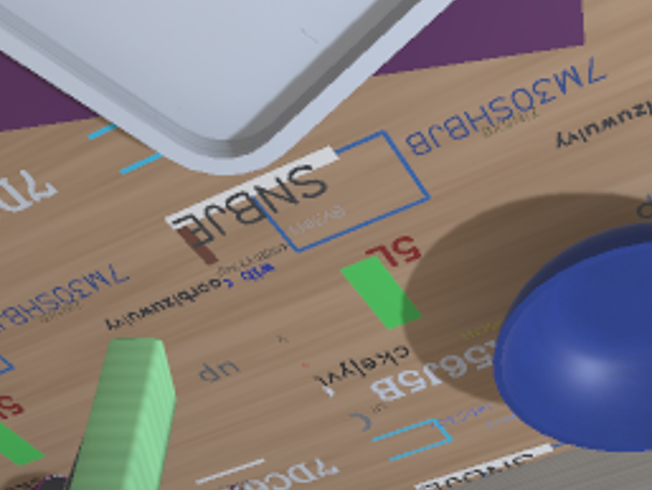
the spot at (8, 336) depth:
40.6 centimeters
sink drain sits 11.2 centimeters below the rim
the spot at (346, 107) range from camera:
32.5 centimeters
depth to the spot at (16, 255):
37.6 centimeters
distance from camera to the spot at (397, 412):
42.8 centimeters
